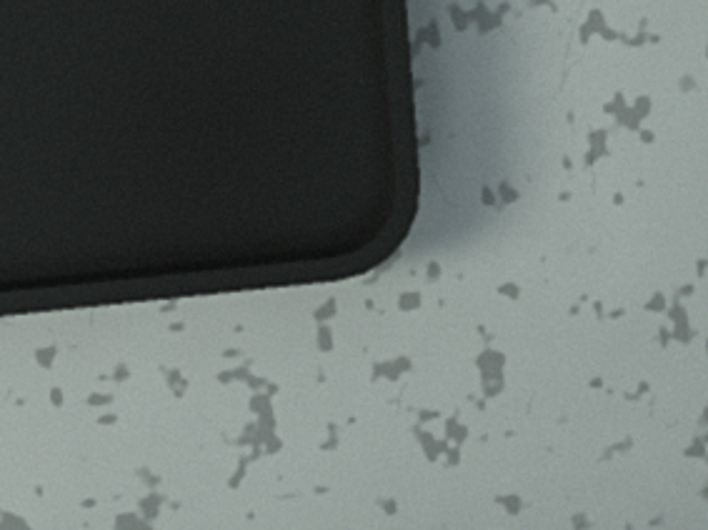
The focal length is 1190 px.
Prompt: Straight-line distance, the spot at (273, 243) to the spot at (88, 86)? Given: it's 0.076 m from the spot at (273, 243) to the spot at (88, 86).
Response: 0.076 m

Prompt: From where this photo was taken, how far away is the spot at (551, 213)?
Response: 0.388 m

